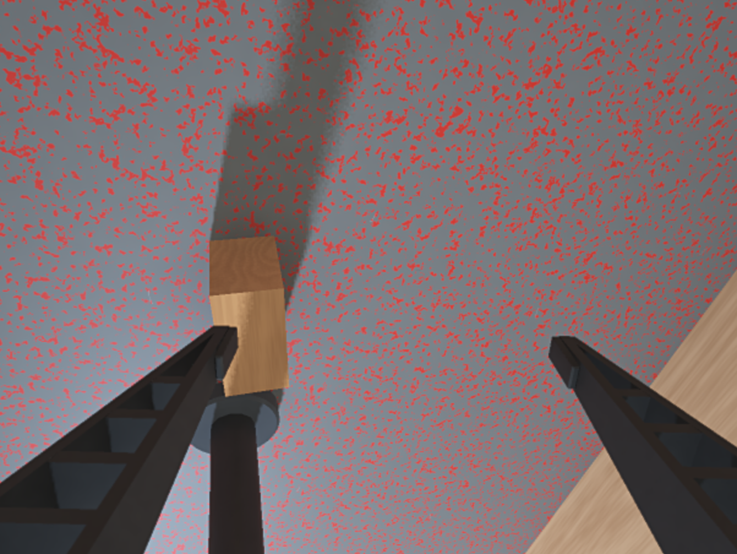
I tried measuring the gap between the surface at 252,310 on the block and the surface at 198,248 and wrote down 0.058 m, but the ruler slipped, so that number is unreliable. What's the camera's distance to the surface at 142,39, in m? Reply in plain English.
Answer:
The camera is 0.31 m from the surface at 142,39.
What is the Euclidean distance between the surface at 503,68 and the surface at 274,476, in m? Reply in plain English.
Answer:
It comes to 0.488 m.
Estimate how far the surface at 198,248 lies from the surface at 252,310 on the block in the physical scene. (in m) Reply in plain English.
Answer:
Looks like 0.079 m.
